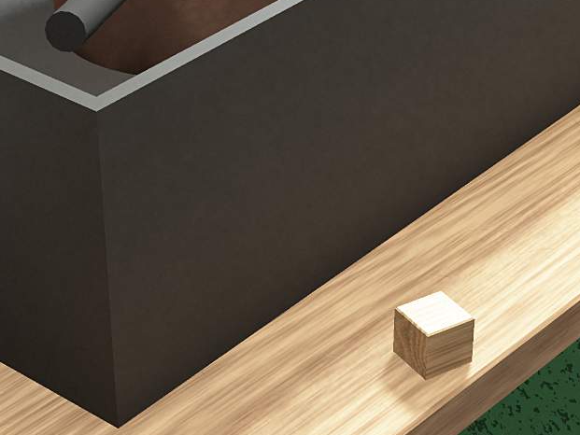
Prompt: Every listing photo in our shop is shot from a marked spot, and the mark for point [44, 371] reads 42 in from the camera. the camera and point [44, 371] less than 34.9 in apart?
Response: No

